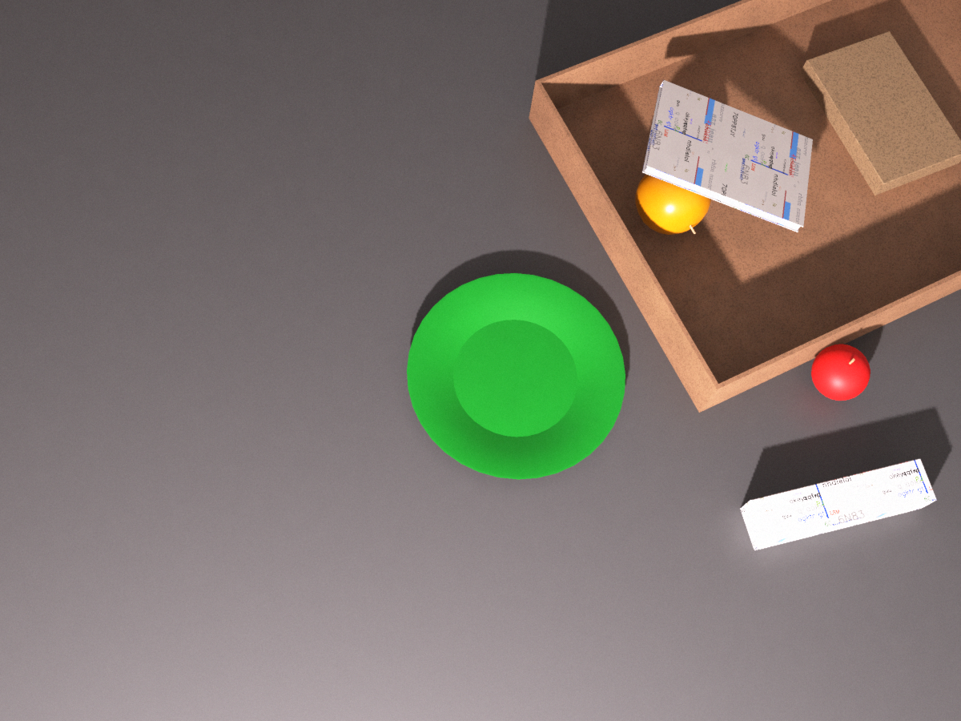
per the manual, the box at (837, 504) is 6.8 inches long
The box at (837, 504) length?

6.8 inches

